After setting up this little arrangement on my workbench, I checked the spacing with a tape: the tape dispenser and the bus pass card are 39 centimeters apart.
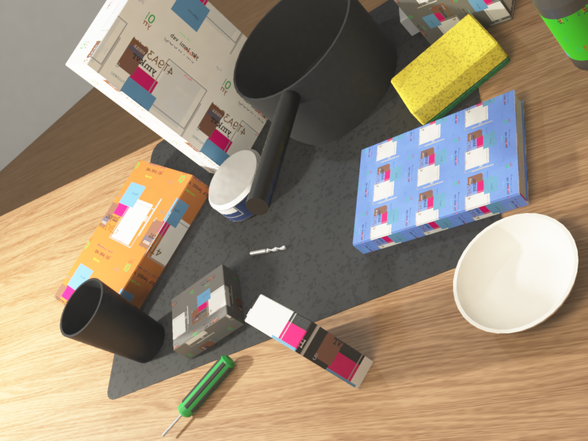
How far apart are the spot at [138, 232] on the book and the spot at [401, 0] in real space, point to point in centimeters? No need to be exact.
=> 44 centimeters
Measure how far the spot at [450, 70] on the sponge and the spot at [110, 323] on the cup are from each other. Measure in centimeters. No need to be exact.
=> 45 centimeters
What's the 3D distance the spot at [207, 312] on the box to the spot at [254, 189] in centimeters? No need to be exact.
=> 18 centimeters
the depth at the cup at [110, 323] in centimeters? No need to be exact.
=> 84 centimeters
